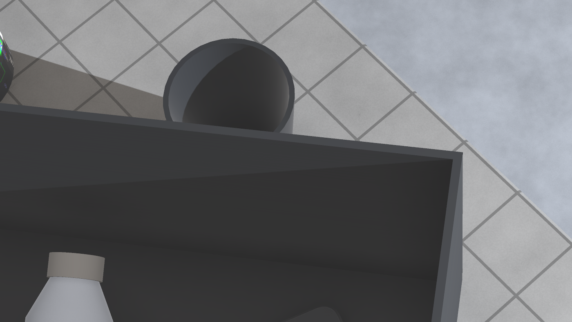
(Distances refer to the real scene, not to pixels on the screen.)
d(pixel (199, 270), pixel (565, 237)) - 20.8 cm
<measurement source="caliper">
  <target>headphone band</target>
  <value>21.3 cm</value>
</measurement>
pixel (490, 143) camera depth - 192.7 cm
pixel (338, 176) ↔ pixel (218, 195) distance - 7.8 cm
